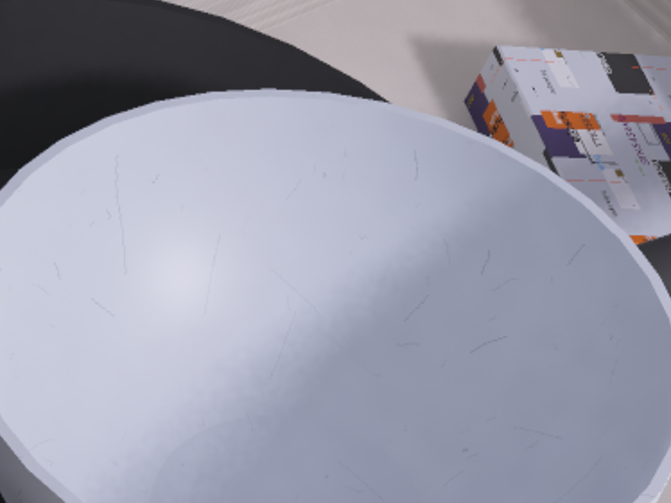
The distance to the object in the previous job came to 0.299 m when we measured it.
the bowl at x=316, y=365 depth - 0.78 m
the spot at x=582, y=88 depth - 0.993 m
